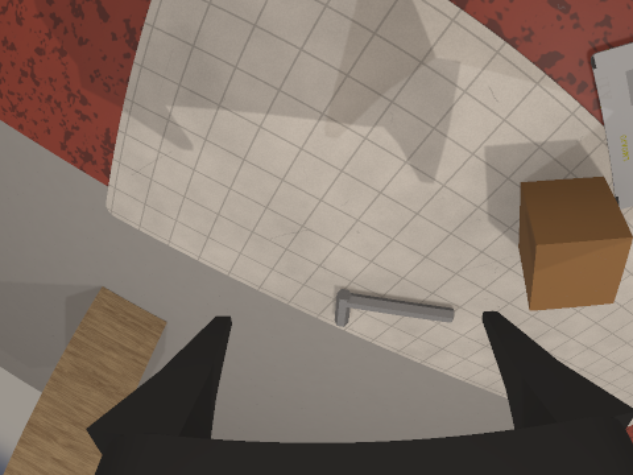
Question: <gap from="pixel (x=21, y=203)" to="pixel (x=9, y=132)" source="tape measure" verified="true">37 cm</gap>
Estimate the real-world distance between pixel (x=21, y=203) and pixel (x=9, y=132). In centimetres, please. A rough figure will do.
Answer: 37

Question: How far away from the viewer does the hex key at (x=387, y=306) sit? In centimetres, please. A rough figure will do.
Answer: 26

